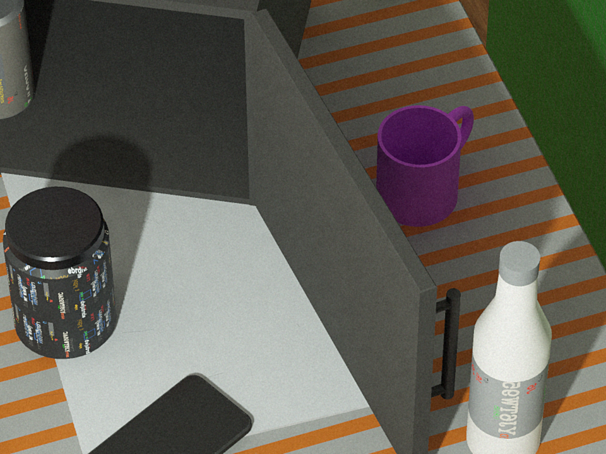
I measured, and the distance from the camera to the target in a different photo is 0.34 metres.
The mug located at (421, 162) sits 2.3 metres from the camera.
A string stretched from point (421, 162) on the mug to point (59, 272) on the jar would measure 0.4 metres.
